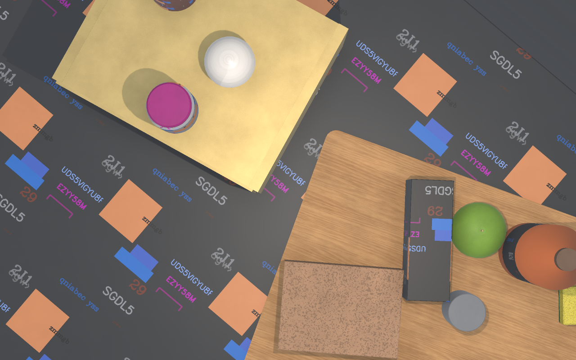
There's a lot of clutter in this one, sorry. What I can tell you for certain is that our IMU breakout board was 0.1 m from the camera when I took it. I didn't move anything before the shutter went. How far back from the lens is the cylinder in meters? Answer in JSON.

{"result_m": 2.04}

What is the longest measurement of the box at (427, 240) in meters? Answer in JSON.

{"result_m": 0.17}

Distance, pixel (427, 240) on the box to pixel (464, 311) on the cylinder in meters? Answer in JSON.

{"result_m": 0.12}

